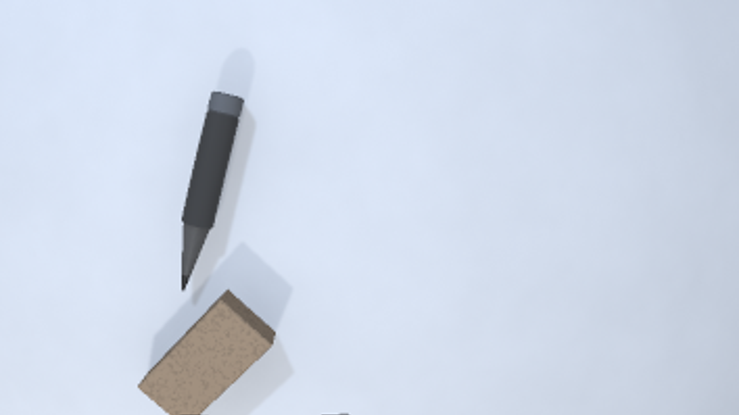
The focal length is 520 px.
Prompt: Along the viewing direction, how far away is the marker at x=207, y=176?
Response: 23 cm

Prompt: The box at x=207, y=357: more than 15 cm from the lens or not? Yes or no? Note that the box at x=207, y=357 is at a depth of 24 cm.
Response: yes

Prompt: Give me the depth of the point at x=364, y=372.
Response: 27 cm

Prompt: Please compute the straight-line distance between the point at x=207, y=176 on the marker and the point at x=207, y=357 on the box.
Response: 9 cm

